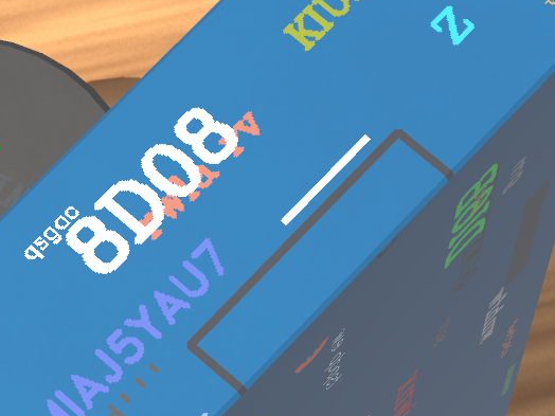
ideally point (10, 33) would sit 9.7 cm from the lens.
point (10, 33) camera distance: 87.6 cm
